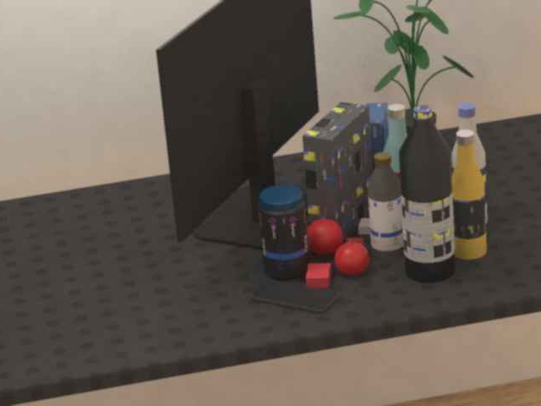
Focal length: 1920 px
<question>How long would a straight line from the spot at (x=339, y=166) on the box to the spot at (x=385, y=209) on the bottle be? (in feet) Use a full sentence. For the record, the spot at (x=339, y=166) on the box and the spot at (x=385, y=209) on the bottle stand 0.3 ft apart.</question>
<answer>The distance from the spot at (x=339, y=166) on the box to the spot at (x=385, y=209) on the bottle is 0.3 ft.</answer>
